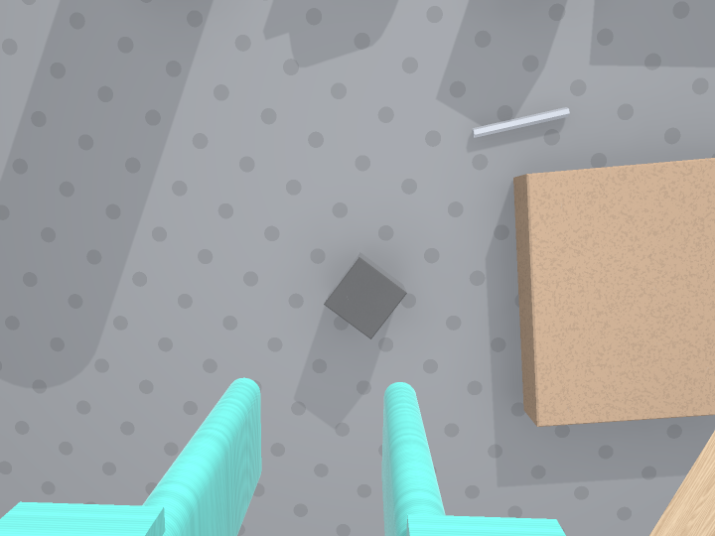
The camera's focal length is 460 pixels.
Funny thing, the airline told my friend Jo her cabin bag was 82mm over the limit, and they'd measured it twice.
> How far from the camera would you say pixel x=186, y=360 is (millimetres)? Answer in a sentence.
It's 236mm away.
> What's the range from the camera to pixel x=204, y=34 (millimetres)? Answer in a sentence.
I'd estimate 218mm.
